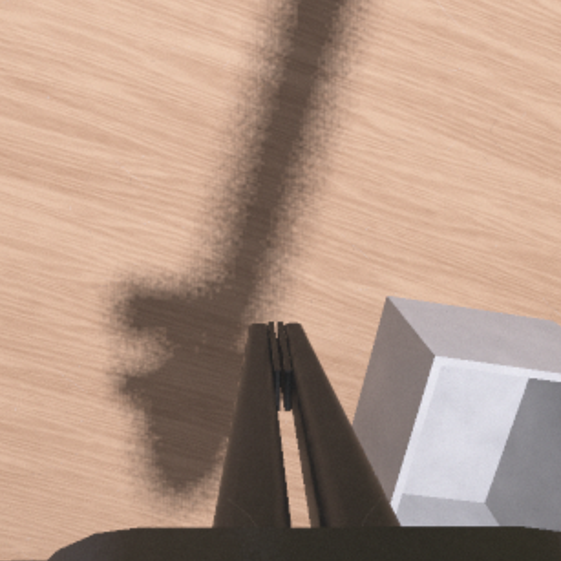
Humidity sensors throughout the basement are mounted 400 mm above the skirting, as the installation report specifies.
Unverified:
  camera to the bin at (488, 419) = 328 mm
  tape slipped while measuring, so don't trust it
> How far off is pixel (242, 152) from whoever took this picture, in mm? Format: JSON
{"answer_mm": 336}
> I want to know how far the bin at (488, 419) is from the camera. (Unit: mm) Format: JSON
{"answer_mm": 431}
